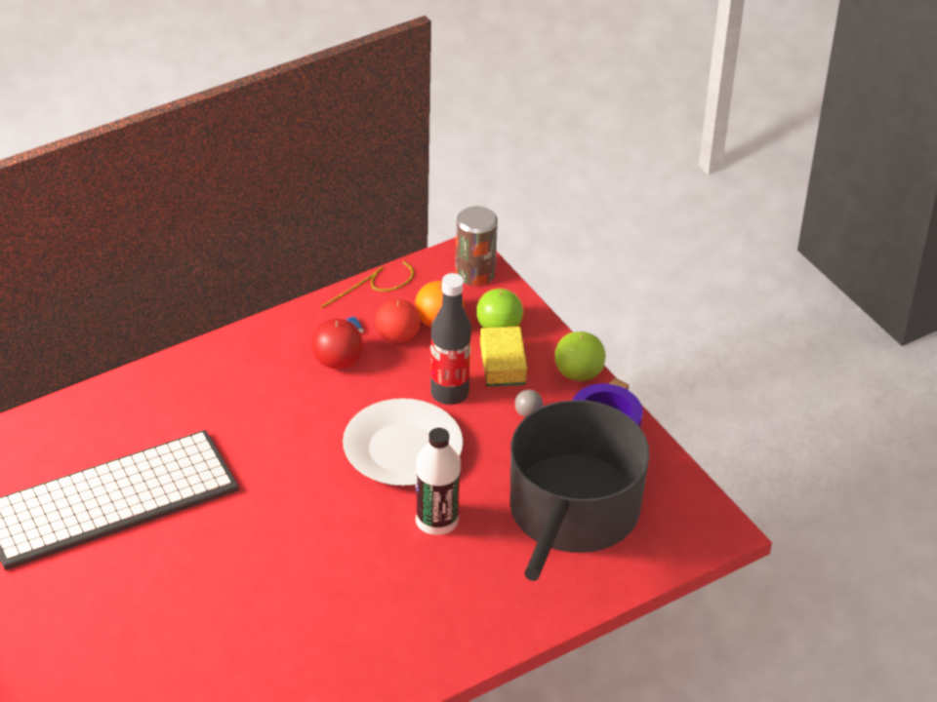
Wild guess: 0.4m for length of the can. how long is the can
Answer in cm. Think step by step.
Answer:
Distance: about 355.0 cm
Opposite edges: (475, 286), (477, 206)
Span in pixels = sqrt((477 - 475)^2 + (286 - 206)^2) = 80 px
Focal length: about 2210 px
True span = distance * span in pixels / focal length = 355.0 * 80 / 2210 = 12.9 cm
